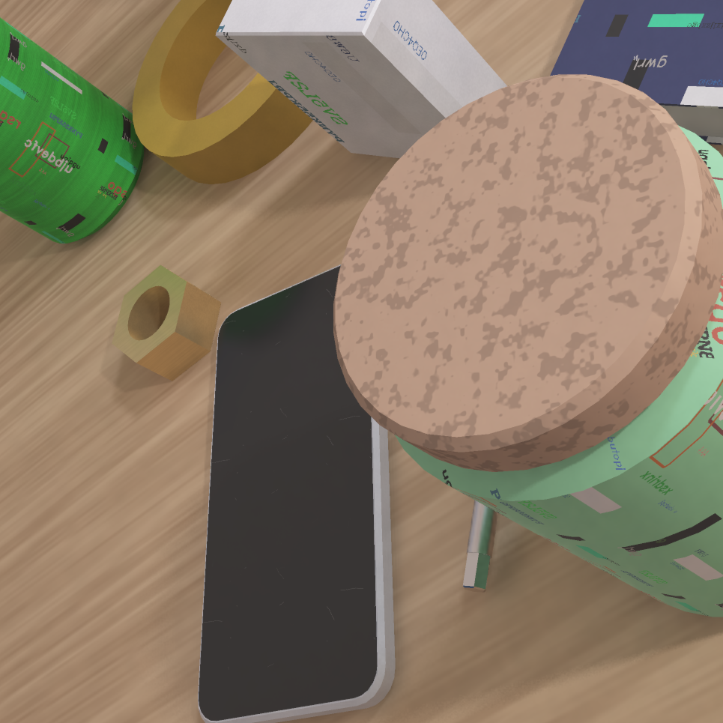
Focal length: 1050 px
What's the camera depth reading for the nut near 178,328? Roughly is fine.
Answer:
16 in
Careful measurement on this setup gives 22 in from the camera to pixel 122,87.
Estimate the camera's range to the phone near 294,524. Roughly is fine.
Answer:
14 in
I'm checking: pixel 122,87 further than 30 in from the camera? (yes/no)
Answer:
No
